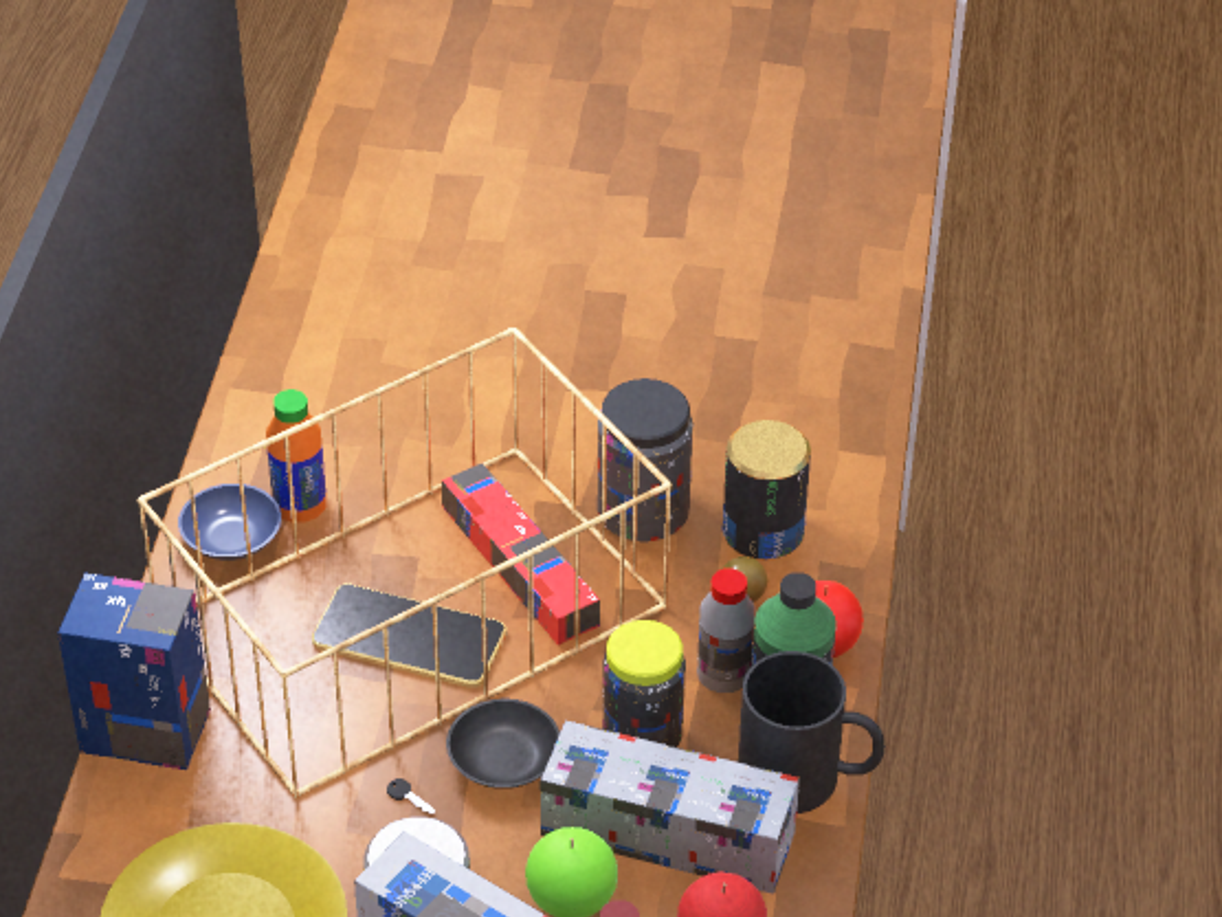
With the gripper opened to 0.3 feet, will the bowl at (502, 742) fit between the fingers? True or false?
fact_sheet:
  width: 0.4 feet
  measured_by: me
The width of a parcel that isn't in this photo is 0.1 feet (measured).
False.
